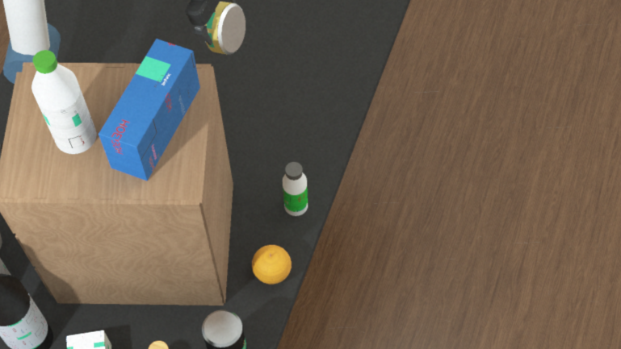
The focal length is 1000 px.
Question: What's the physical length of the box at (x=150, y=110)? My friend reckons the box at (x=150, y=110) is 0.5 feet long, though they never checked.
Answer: Around 0.7 feet

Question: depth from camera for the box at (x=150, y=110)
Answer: Around 4.7 feet

